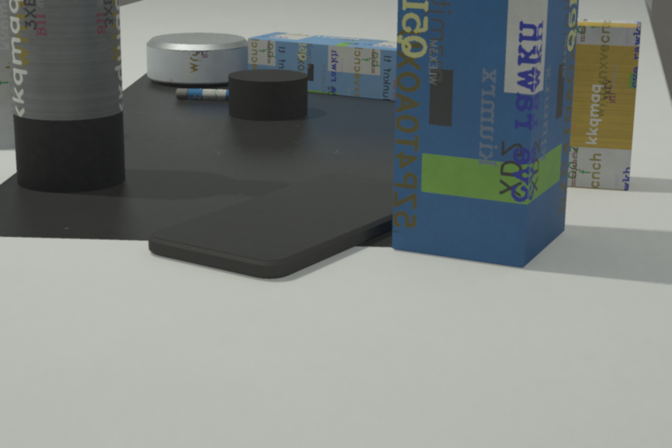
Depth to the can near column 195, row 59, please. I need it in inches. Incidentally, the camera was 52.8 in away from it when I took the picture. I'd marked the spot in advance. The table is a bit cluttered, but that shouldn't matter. 52.8 in.
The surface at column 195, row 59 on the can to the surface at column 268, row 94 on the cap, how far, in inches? 7.7 in.
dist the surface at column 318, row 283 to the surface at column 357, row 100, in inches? 23.4 in.
